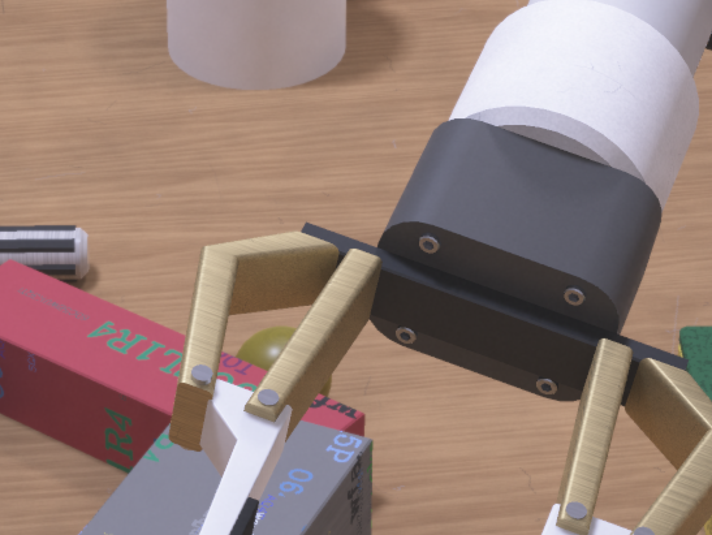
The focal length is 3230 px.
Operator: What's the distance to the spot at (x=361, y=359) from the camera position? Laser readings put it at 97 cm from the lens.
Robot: 97 cm.
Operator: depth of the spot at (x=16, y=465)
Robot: 92 cm.
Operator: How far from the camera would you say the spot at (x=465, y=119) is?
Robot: 54 cm.
